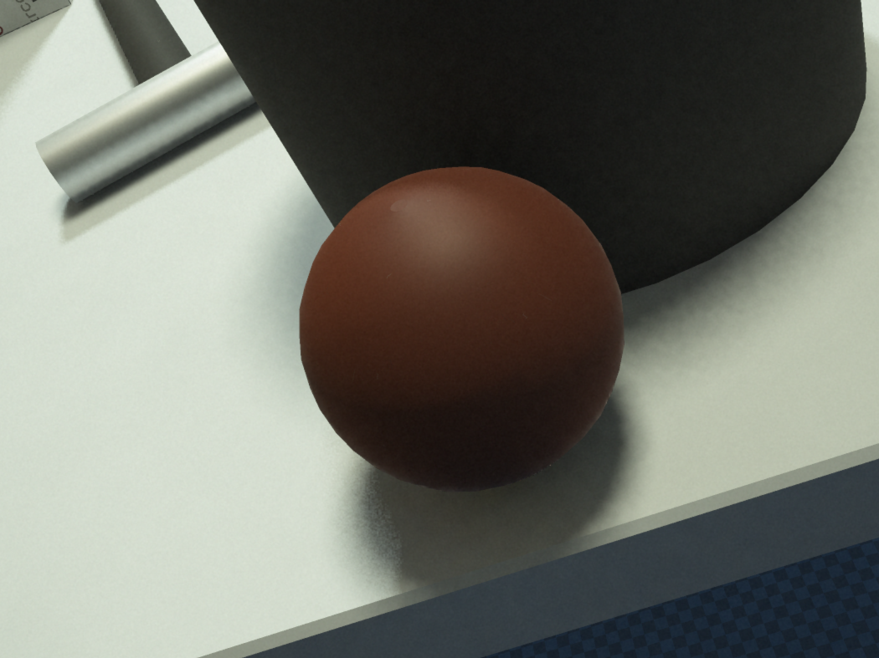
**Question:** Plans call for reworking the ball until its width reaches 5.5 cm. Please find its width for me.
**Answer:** 6.2 cm.

